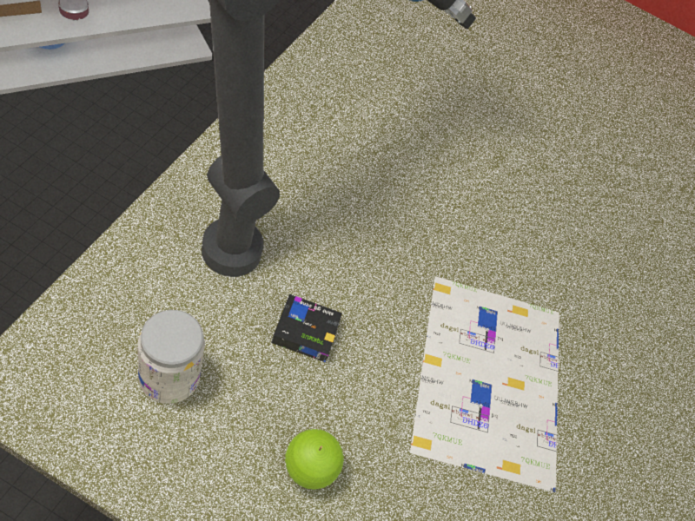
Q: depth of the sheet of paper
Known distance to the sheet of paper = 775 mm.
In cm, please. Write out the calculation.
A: Distance from the camera ~ 77.5 cm (given)
There's nothing to calculate: the depth is 77.5 cm.
